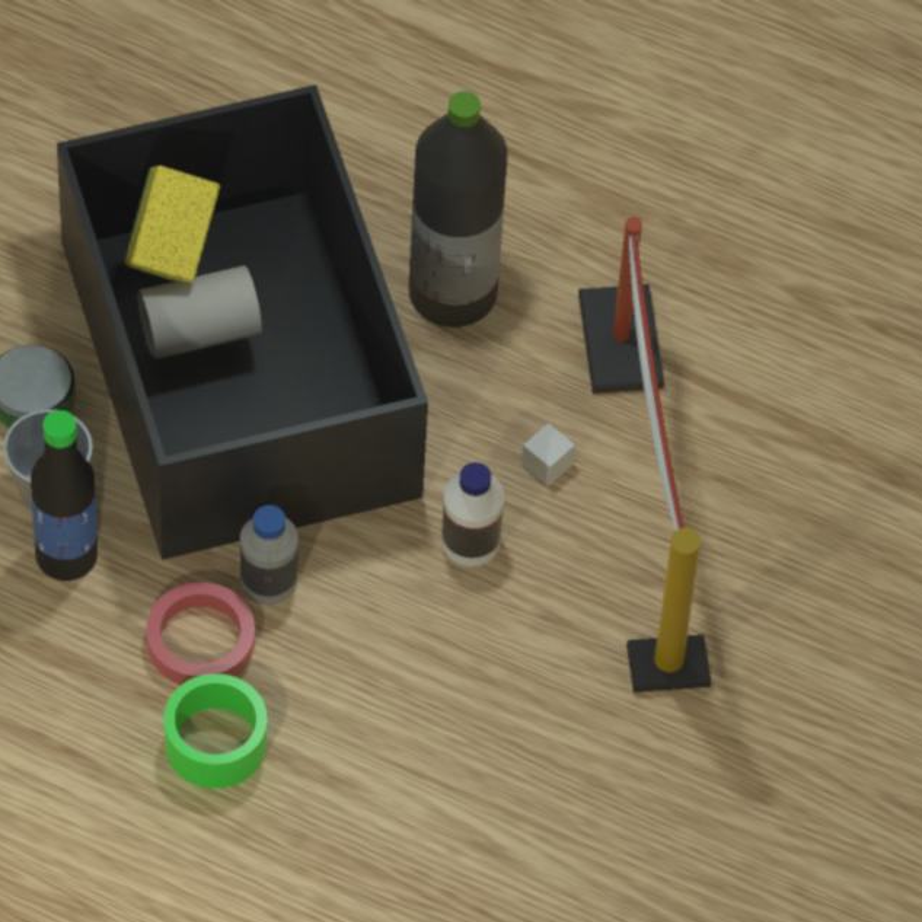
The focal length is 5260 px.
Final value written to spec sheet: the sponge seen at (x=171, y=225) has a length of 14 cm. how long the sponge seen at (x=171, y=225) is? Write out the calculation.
True size = 14.0 cm (given)
There's nothing to calculate: the length is 14.0 cm.
